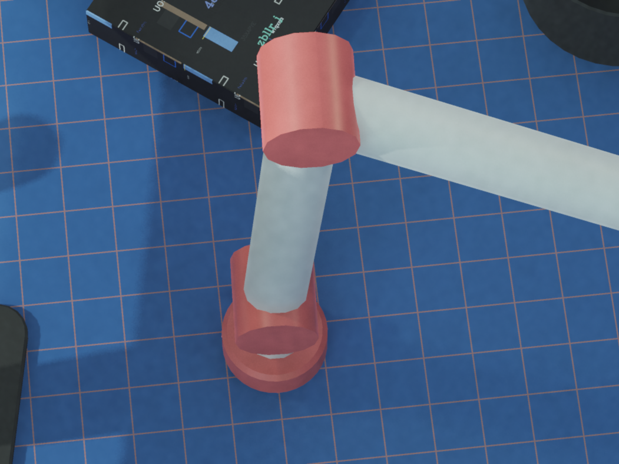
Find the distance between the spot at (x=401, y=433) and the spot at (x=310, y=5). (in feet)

1.2 feet

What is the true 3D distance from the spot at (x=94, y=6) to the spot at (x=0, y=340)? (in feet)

1 foot

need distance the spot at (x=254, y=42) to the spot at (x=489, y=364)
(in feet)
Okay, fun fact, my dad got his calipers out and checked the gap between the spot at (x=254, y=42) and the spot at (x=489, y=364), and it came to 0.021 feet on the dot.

That 0.021 feet doesn't fit this picture. I'd estimate 1.1 feet.

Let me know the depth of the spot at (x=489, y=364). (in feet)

7.9 feet

